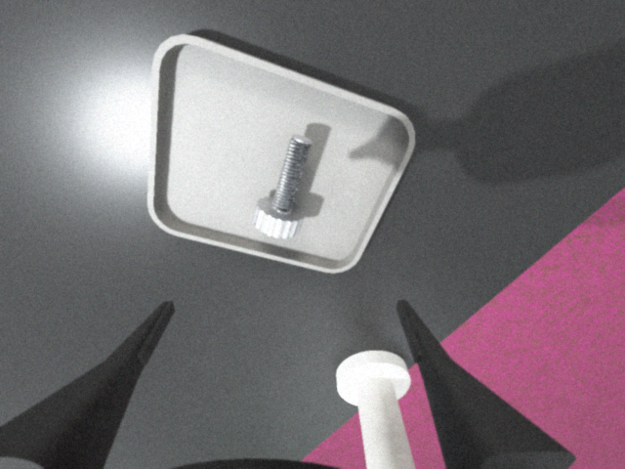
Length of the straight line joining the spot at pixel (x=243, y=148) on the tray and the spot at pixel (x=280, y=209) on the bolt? 5.4 cm.
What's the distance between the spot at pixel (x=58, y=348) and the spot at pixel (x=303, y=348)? 28.5 cm.
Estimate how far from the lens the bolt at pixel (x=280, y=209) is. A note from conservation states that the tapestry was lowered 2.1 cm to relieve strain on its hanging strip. 21.9 cm.
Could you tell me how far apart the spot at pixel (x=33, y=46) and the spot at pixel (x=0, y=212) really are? 14.6 cm.
